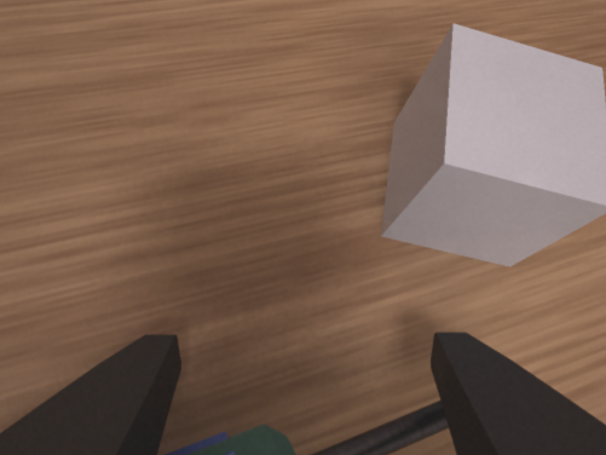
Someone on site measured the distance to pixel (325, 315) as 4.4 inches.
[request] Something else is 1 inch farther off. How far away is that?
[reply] That comes to 5.4 inches.
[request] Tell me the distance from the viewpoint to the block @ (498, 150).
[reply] It's 3.7 inches away.
